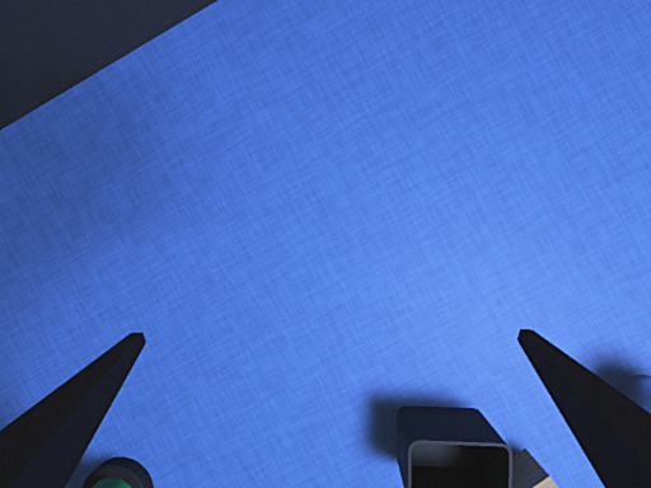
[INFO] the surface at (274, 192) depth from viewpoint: 45 centimeters.
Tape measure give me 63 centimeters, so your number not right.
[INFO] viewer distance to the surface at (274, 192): 63 centimeters.
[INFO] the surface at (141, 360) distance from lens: 65 centimeters.
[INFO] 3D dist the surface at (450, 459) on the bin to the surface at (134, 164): 79 centimeters.
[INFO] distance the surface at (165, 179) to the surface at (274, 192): 20 centimeters.
